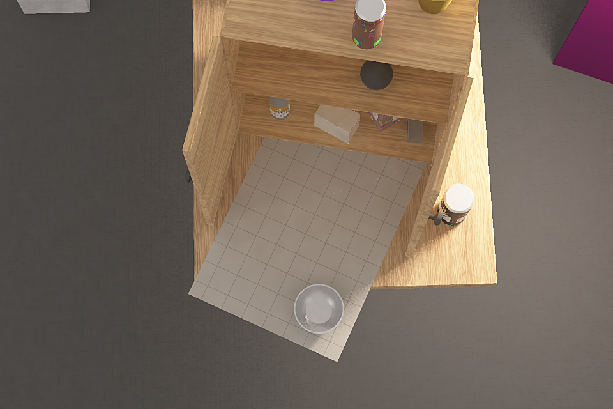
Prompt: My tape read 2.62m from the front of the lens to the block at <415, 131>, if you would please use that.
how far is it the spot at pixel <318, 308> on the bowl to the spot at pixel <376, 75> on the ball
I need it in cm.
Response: 55 centimetres

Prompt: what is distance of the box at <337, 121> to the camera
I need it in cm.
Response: 257 centimetres

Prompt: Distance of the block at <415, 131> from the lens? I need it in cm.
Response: 262 centimetres

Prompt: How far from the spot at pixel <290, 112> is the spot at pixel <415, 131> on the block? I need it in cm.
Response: 29 centimetres

